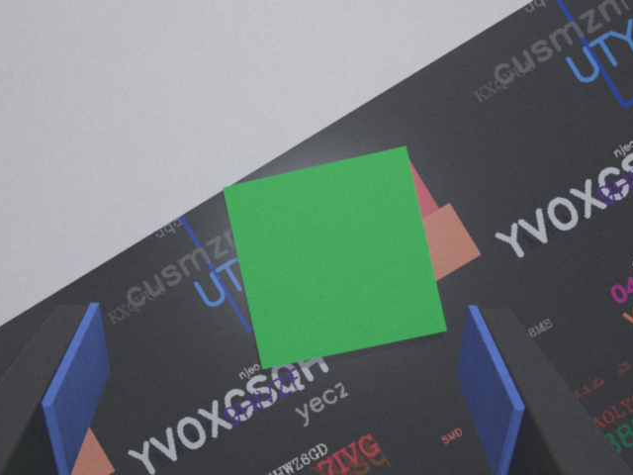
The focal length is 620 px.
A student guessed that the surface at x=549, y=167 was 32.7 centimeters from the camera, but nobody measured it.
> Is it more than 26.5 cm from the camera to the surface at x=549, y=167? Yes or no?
no
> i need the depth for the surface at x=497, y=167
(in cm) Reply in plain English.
22.1 cm or so.
